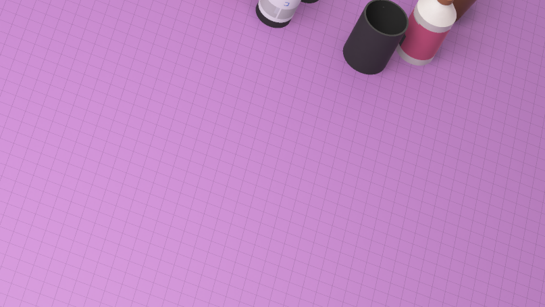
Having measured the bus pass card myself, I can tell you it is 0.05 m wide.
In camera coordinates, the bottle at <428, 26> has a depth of 3.99 m.
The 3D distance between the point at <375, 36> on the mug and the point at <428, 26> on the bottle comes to 0.1 m.
